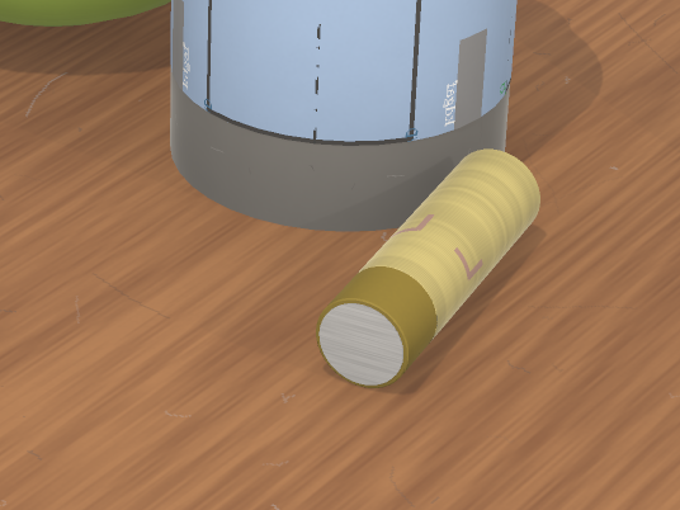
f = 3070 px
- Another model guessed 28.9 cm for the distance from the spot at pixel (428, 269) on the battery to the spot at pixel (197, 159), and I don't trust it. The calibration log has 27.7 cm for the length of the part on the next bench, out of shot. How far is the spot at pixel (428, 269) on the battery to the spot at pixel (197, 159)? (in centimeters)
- 5.6 cm
